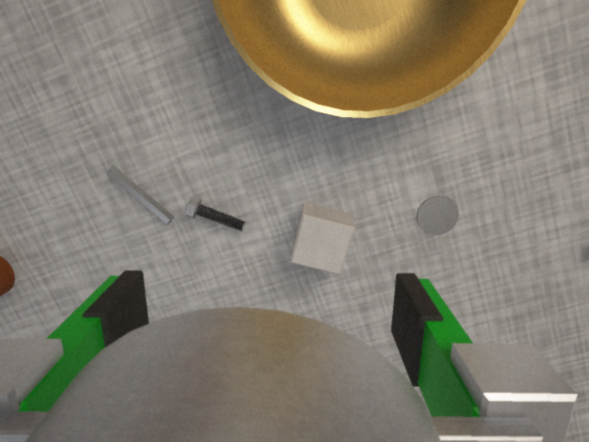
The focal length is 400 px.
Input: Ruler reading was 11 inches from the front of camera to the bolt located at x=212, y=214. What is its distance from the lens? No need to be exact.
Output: 11 inches
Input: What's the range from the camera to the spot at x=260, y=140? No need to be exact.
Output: 11 inches
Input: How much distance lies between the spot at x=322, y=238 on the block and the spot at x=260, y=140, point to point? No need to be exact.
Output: 3 inches
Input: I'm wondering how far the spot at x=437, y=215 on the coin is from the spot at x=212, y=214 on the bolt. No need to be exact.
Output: 6 inches
